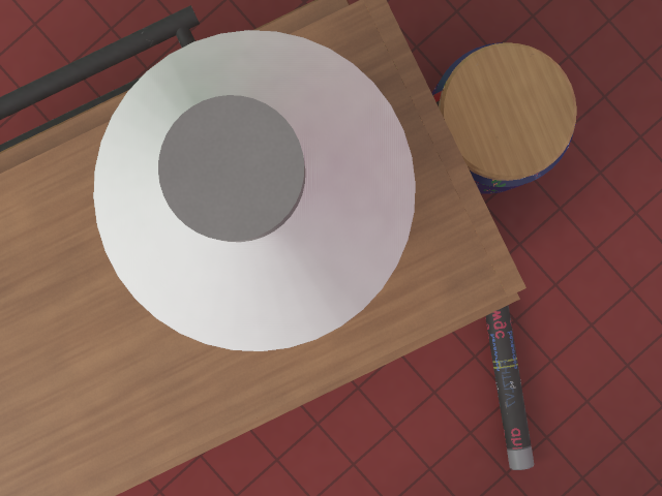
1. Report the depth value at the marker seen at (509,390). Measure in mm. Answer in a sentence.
Its depth is about 753 millimeters.
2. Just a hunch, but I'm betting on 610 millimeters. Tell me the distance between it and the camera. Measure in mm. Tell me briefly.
Depth: 753 millimeters.
